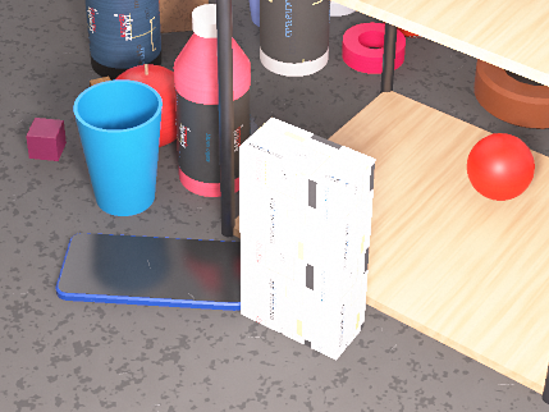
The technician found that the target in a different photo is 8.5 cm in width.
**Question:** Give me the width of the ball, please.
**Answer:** 5.3 cm

